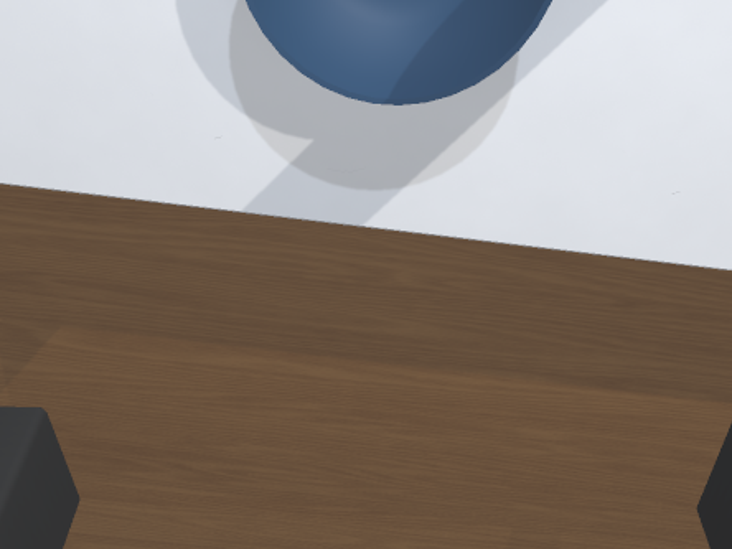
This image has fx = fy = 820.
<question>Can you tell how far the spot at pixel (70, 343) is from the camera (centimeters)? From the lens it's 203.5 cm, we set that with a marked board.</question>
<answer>203.5 cm</answer>
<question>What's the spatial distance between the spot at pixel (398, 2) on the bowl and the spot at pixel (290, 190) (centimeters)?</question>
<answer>16.7 cm</answer>
